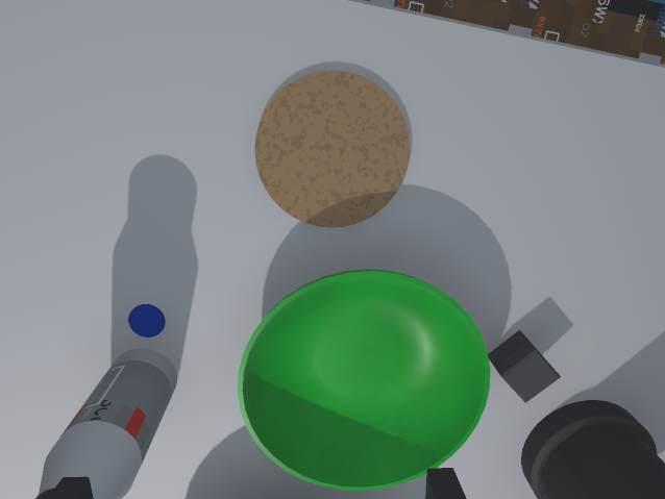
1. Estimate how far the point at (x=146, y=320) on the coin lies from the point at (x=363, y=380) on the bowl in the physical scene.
14.6 centimetres.
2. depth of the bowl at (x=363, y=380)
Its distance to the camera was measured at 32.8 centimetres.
32.8 centimetres.
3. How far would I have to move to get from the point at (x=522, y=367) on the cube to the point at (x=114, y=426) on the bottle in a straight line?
23.6 centimetres.
